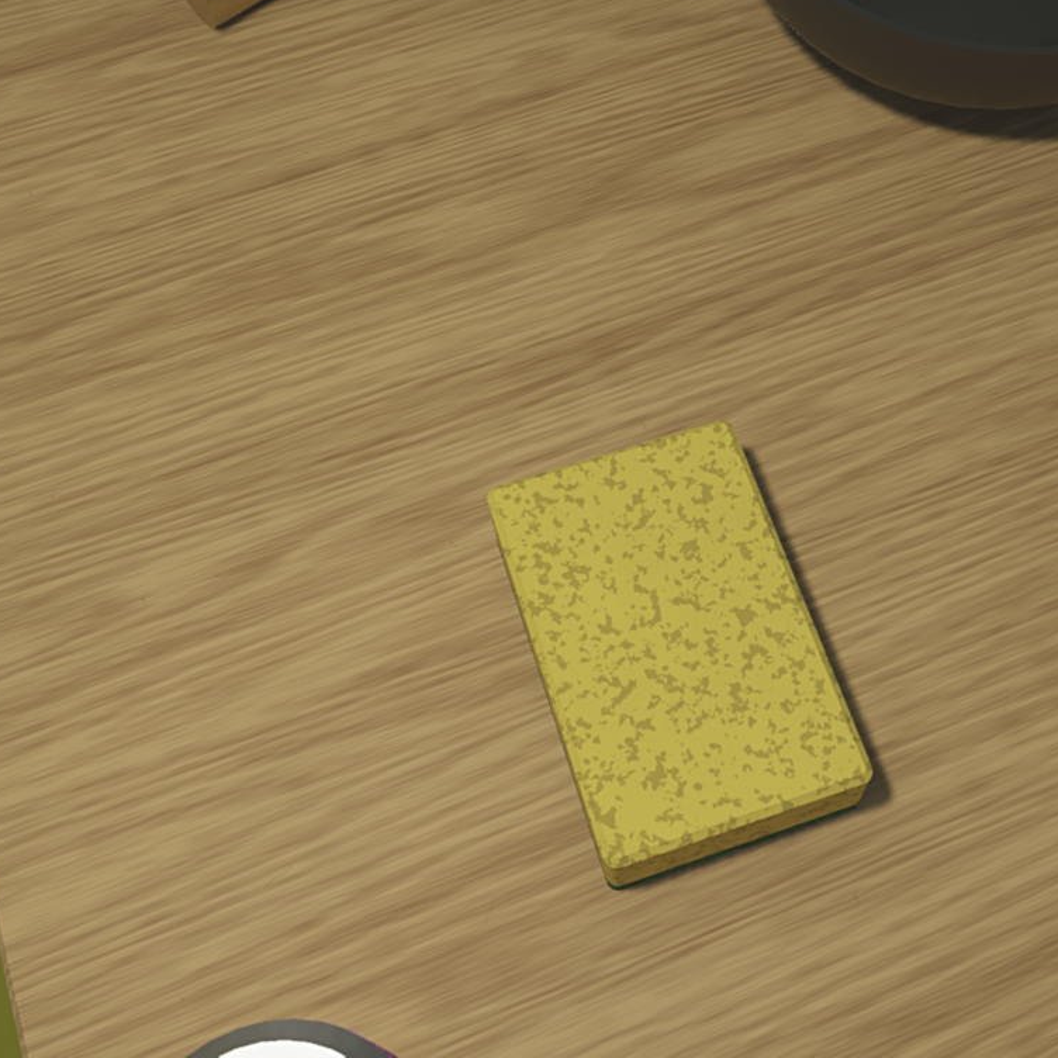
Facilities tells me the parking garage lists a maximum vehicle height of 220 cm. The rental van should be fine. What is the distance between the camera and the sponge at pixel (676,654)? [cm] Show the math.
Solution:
True span ≈ 7.1 cm
Edges: (546, 692), (805, 606)
Apparent span = √((805 - 546)² + (692 - 606)²) = 273 px
Focal length ≈ 1490 px
Depth = focal length × true span / apparent span = 1490 × 7.1 / 273 = 38.8 cm
